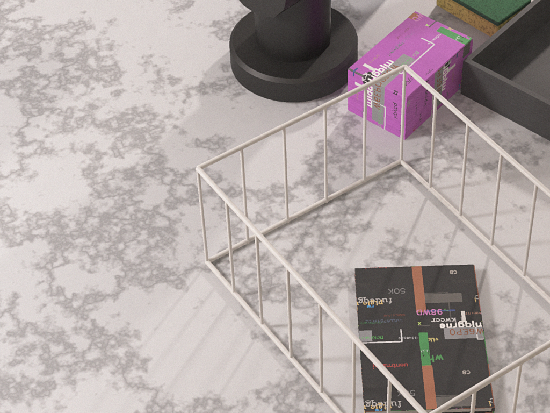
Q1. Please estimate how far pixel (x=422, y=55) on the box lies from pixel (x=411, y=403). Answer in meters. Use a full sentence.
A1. Going straight from pixel (x=422, y=55) on the box to pixel (x=411, y=403) covers 0.514 meters.

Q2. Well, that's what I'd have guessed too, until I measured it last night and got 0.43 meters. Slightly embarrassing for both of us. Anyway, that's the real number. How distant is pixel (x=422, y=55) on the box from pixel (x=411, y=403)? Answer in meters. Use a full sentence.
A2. A straight line from pixel (x=422, y=55) on the box to pixel (x=411, y=403) would be 0.43 meters long.

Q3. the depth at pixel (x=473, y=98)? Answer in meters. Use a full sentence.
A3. Along the camera's viewing axis, pixel (x=473, y=98) is 1.359 meters out.

